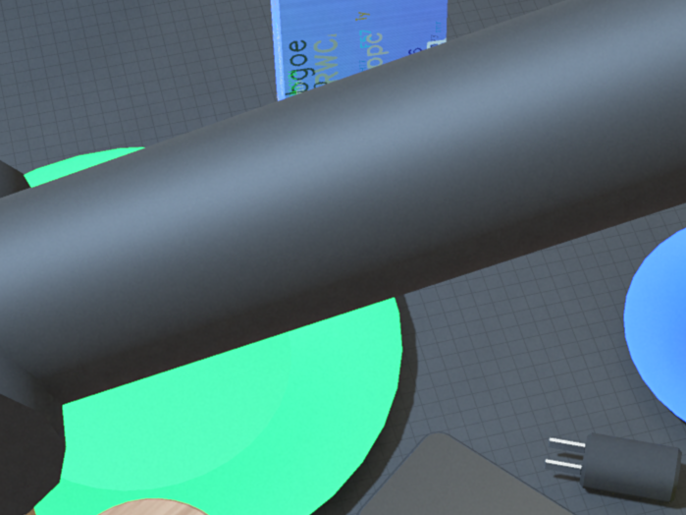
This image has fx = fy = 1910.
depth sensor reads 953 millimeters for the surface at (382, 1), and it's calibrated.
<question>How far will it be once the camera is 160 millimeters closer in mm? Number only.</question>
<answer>793</answer>
